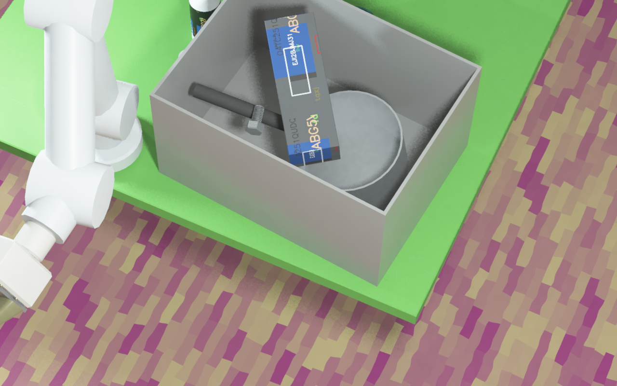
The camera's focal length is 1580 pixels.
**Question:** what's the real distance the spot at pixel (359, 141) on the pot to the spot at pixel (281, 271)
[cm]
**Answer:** approximately 81cm

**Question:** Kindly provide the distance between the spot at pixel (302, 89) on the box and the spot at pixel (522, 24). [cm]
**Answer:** approximately 53cm

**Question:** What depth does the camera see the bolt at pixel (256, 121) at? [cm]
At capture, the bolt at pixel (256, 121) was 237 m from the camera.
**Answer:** It looks closer to 237cm, so I'd double-check that 237 m.

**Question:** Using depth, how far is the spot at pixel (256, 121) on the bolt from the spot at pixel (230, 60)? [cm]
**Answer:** approximately 23cm

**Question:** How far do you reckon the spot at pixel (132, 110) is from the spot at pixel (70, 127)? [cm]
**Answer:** approximately 31cm

